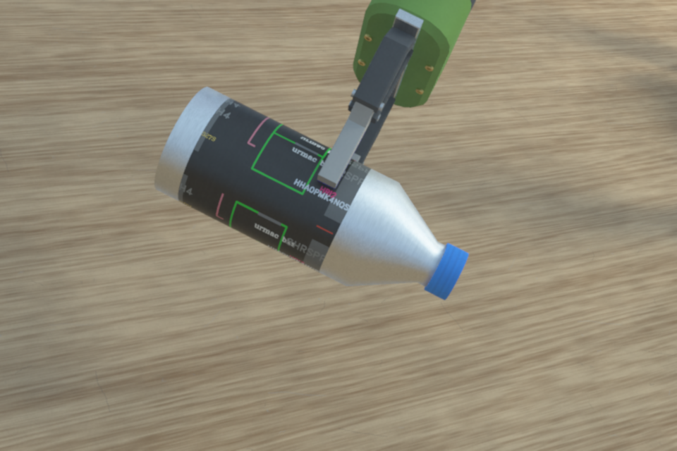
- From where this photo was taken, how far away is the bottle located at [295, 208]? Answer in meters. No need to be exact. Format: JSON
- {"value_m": 0.52}
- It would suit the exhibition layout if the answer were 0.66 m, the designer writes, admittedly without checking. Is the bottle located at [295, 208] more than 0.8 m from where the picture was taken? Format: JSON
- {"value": false}
